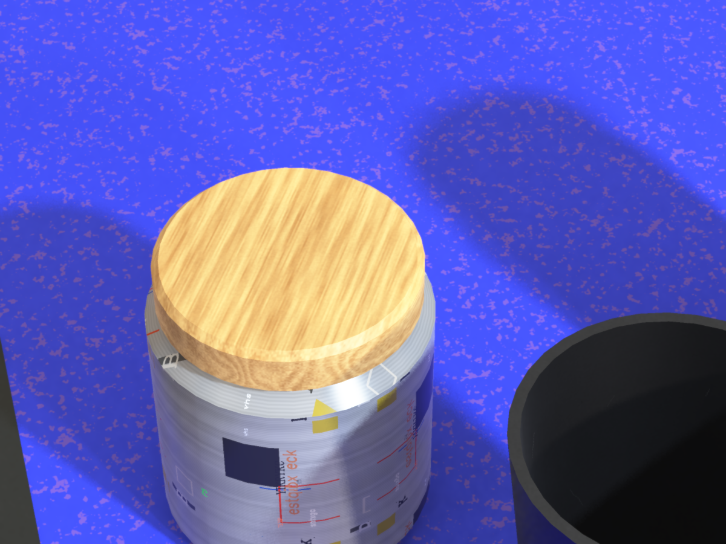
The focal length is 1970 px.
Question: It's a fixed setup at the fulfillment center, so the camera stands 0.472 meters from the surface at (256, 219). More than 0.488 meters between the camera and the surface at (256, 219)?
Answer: no

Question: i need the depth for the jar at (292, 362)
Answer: approximately 0.442 meters

